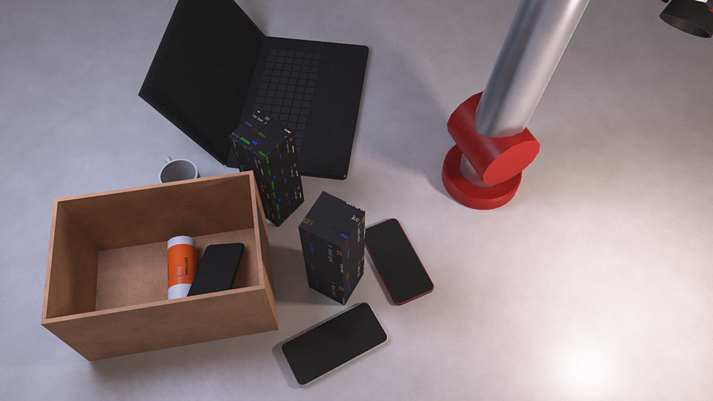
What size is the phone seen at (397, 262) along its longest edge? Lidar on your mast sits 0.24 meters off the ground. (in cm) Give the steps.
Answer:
Distance ≈ 103.0 cm
Edge pixels: (377, 223), (416, 298)
Span in the image = √((416 − 377)² + (298 − 223)²) = 85 px
Focal length ≈ 600 px
True span = distance × span in the image ÷ focal length = 103.0 × 85 ÷ 600 = 14.6 cm
